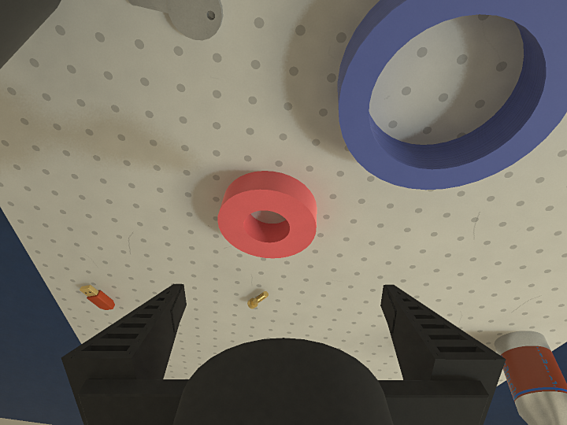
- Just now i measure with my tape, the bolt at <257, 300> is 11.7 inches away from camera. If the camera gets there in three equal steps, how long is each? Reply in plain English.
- That would be 3.9 inches.
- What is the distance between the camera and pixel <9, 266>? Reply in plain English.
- 60.7 inches from the camera.
